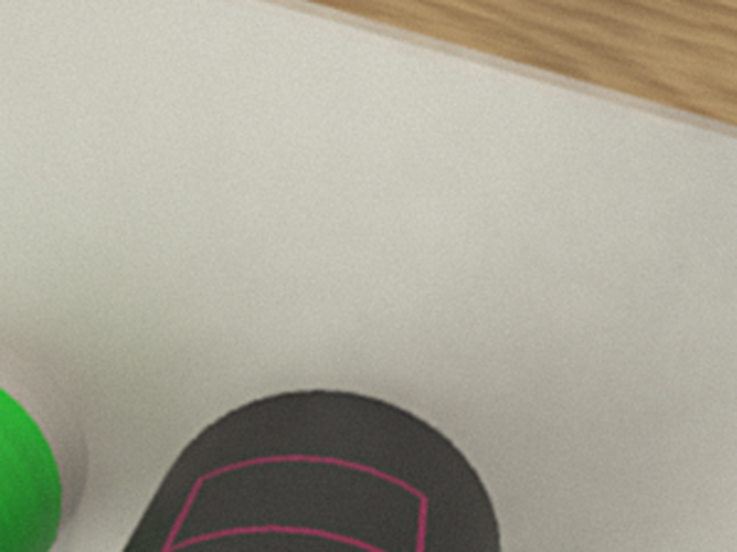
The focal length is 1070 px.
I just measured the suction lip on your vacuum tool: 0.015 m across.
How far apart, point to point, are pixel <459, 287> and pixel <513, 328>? 0.014 m
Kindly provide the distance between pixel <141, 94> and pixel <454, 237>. 0.067 m
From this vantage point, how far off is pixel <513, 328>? 0.217 m
